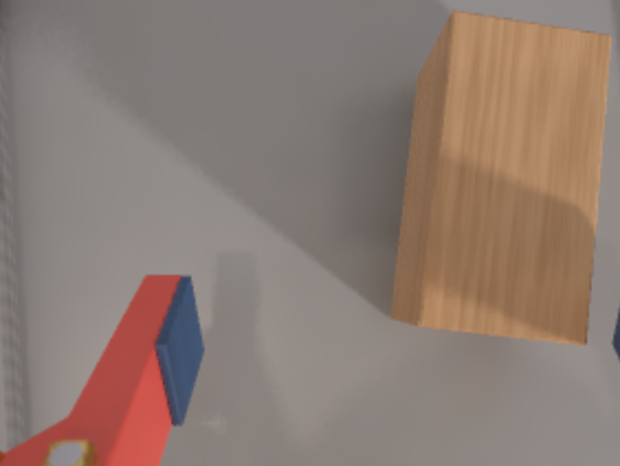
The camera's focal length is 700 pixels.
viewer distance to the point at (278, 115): 20.1 cm
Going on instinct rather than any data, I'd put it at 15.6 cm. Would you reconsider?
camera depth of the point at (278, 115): 20.1 cm
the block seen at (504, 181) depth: 15 cm
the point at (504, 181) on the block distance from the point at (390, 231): 5.3 cm
